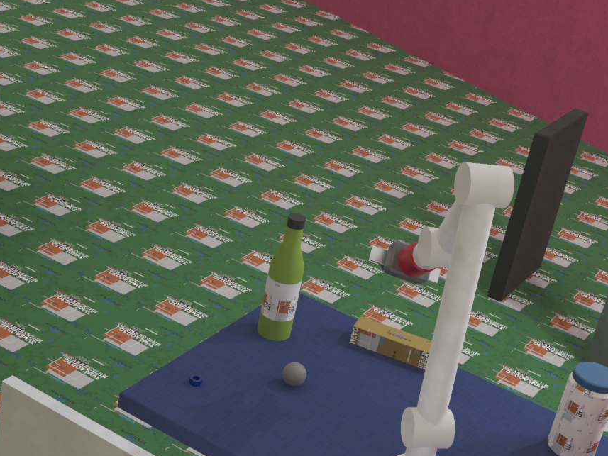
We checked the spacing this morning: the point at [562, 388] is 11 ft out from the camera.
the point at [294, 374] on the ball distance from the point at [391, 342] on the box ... 0.8 ft.
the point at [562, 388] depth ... 11 ft.
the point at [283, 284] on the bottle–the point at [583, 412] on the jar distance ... 1.8 ft.
